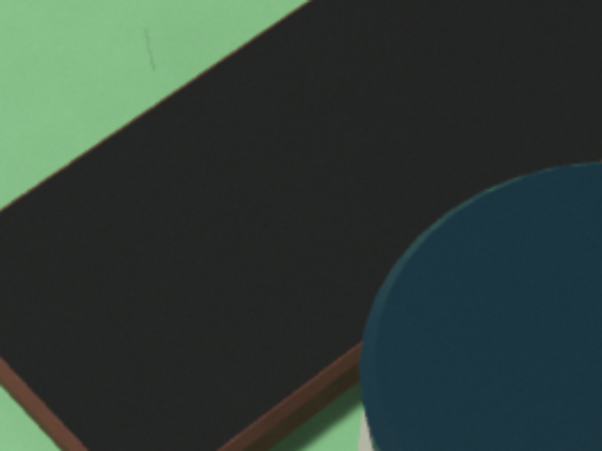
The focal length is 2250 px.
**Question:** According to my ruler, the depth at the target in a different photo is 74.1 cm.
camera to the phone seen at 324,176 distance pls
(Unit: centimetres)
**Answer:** 40.5 centimeters

